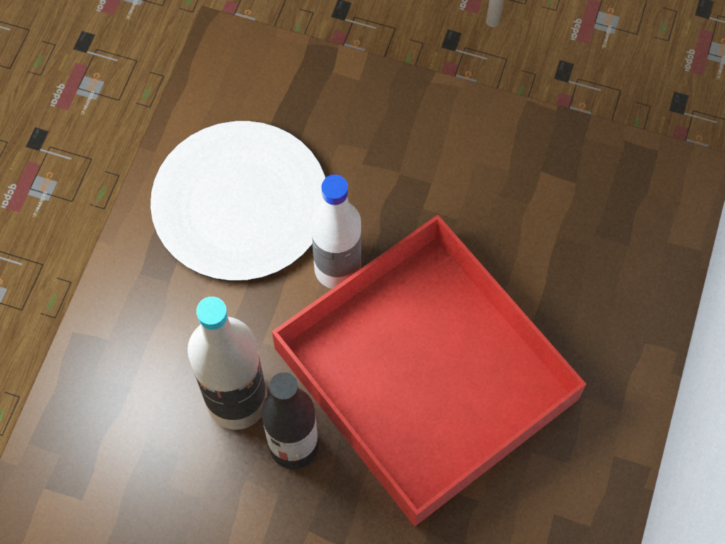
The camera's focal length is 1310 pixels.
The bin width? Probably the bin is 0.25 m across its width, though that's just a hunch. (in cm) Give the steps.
Distance ≈ 159.1 cm
Edge pixels: (340, 432), (510, 298)
Size in the image = sqrt((510 - 340)^2 + (432 - 298)^2) = 216 px
Physical size = distance * size in the image / focal length = 159.1 * 216 / 1310 = 26.2 cm
